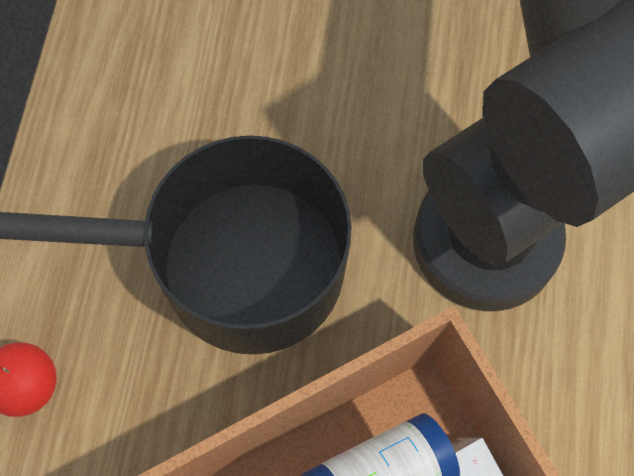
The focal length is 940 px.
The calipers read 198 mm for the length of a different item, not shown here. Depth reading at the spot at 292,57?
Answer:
940 mm.
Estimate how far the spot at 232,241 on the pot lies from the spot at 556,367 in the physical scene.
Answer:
311 mm.
